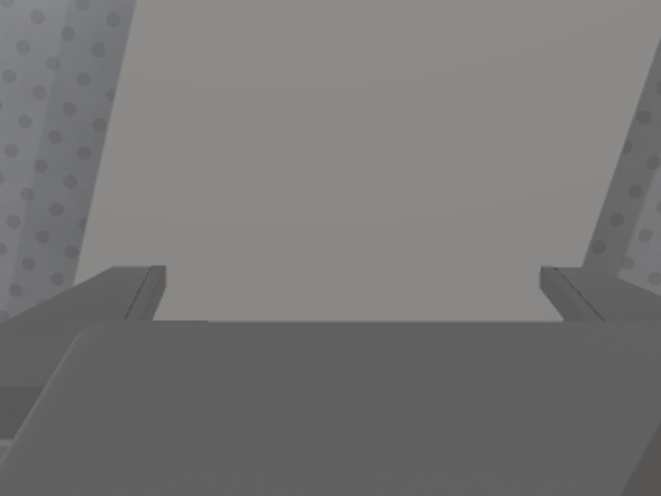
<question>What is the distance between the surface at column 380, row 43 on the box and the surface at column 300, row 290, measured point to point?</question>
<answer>0.111 meters</answer>
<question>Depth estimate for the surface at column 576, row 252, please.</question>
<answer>0.402 meters</answer>
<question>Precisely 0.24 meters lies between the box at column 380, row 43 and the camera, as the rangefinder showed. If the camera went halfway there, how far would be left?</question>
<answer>0.12 meters</answer>
